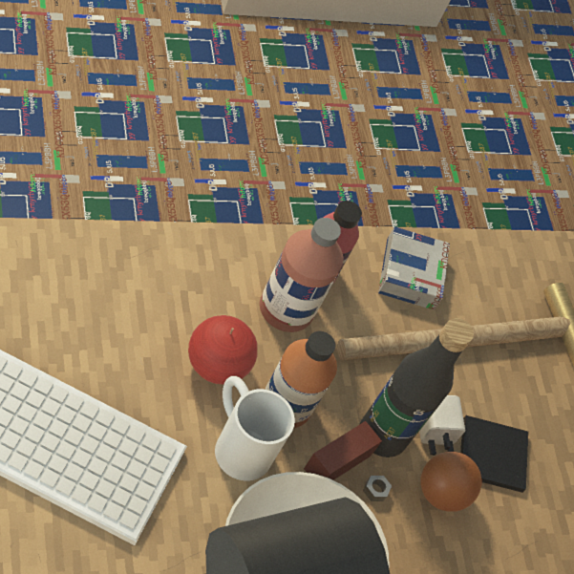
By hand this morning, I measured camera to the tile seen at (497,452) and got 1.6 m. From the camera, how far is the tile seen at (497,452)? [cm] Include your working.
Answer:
Distance from the camera ~ 160.0 cm (given)
There's nothing to calculate: the depth is 160.0 cm.
